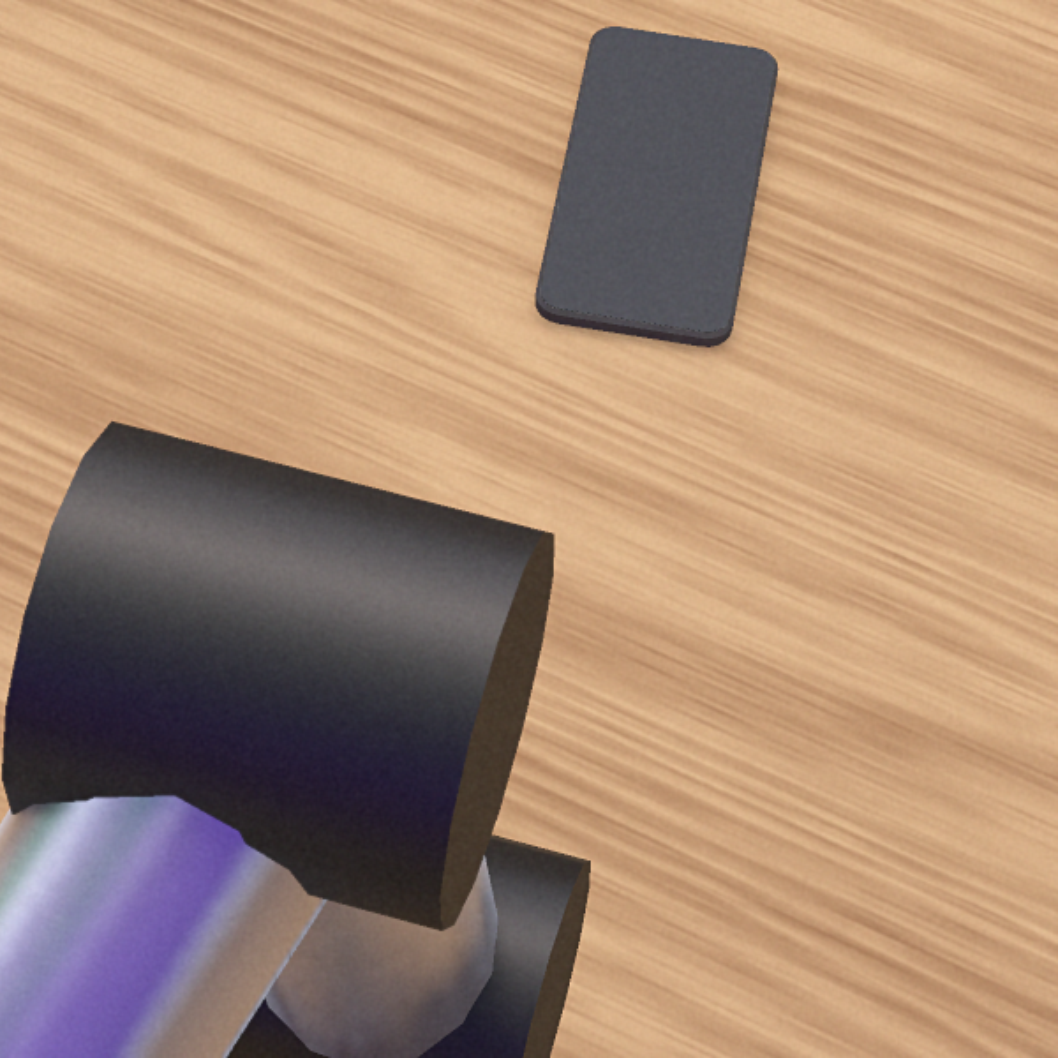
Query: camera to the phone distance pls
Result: 166 cm
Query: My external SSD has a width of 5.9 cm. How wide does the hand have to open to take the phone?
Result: 8 cm
